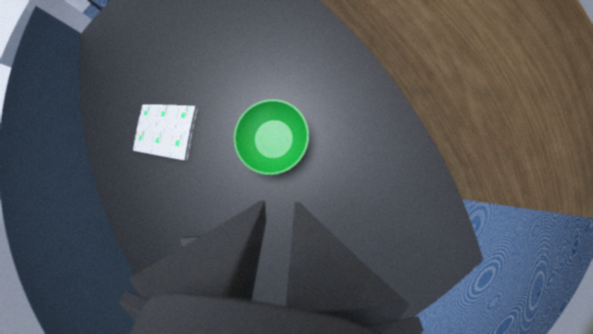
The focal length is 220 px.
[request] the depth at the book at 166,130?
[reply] 16.7 in
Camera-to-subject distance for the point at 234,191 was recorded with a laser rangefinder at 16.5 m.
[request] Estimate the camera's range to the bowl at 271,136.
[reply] 16.3 in
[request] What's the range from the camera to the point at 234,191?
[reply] I think there's been a mix-up: it looks like 16.5 in, not 16.5 m.
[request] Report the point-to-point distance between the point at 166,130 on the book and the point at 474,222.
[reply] 72.9 in
